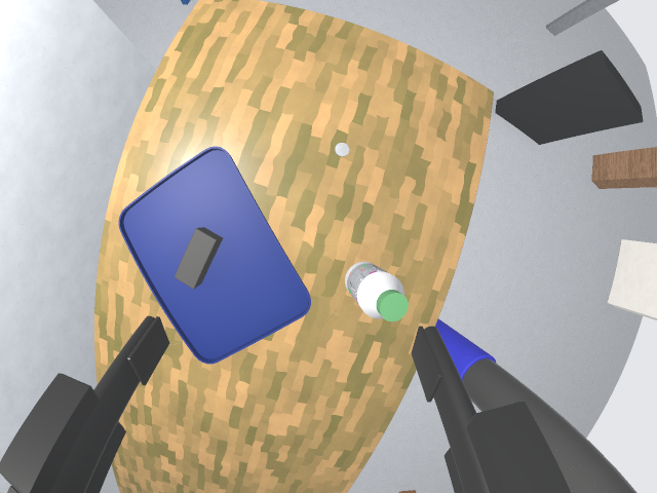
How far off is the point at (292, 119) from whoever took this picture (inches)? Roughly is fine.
14
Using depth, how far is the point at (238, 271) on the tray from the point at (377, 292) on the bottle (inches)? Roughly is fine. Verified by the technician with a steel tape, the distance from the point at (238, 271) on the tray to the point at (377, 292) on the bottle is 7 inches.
7
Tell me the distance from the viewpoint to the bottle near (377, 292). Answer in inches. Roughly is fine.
10
